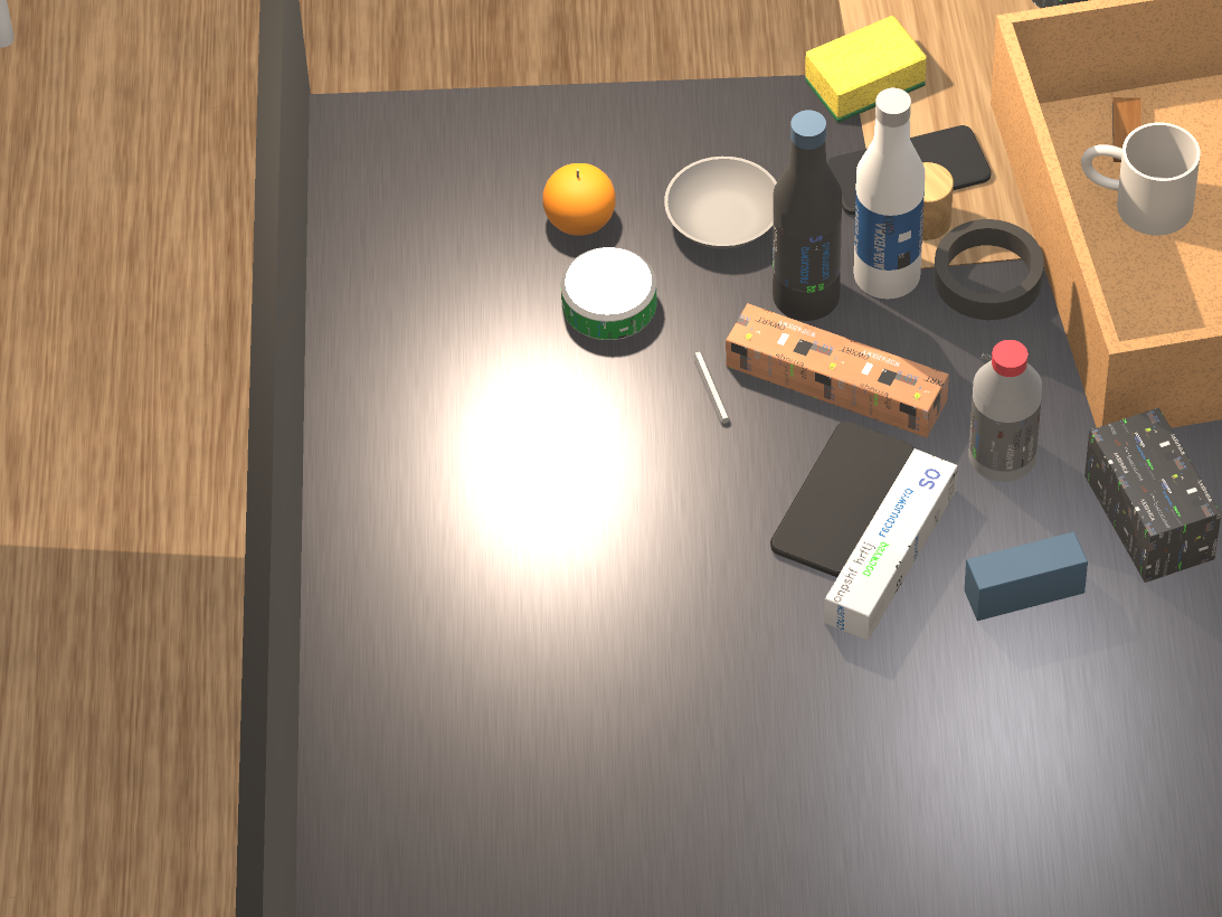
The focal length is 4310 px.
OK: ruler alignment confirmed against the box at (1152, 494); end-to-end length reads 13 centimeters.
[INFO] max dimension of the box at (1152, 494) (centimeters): 13
